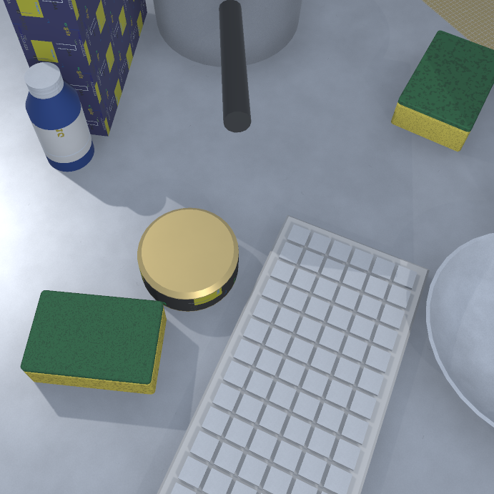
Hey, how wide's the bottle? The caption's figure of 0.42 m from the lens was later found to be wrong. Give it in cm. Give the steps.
Depth: about 54.9 cm
Opposite edges: (33, 126), (81, 106)
Size in the image = sqrt((81 - 33)^2 + (126 - 106)^2) = 52 px
Focal length: about 620 px
Actual size = depth * size in the image / focal length = 54.9 * 52 / 620 = 4.6 cm
